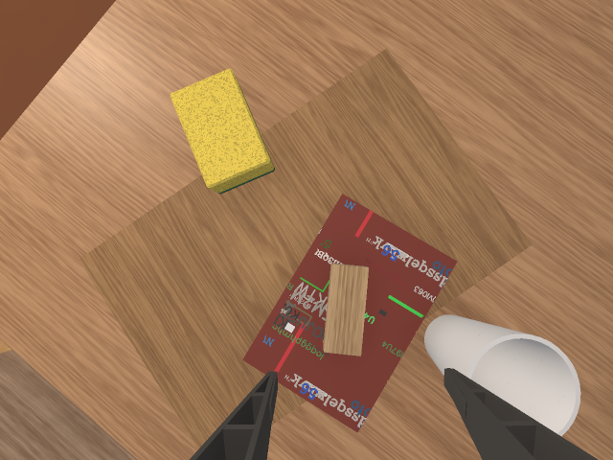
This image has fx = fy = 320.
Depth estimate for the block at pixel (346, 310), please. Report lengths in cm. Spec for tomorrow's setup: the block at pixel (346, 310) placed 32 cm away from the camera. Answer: 29.2
